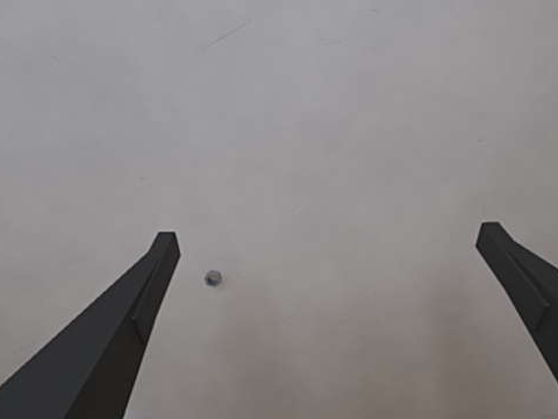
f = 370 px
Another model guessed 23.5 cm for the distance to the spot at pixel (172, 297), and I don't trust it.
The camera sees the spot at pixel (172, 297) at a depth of 25.7 cm.
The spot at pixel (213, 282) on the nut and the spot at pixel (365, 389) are 16.3 cm apart.
